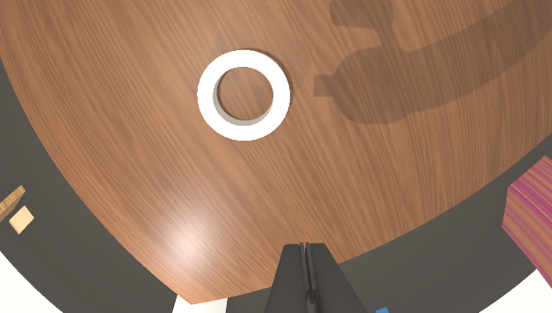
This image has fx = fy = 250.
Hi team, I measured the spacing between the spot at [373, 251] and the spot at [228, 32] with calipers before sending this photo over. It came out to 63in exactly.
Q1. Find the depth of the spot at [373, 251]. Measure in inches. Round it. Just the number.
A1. 58

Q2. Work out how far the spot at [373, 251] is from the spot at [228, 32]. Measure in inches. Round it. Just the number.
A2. 63

